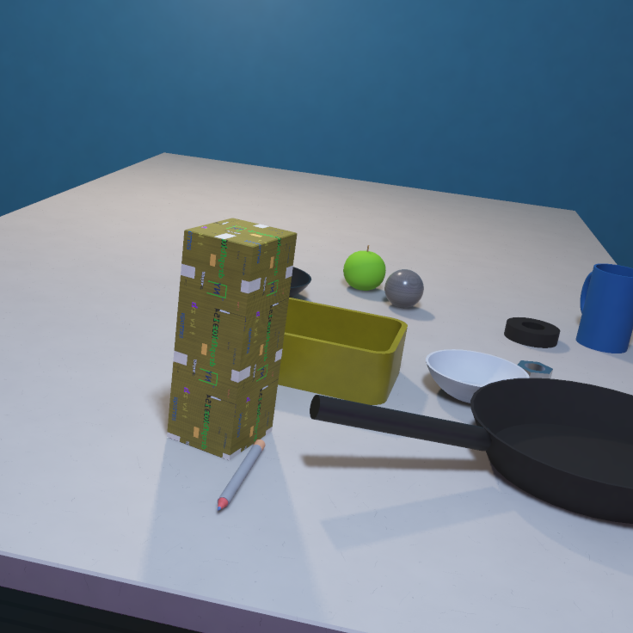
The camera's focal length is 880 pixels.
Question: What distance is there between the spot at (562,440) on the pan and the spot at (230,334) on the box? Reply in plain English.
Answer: The direct distance between the spot at (562,440) on the pan and the spot at (230,334) on the box works out to 0.381 m.

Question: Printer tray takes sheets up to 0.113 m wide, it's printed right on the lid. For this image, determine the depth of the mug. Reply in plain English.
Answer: The z-distance from the camera to the mug is 1.179 m.

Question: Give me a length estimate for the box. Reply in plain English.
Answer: The overall length of the box works out to 0.211 m.

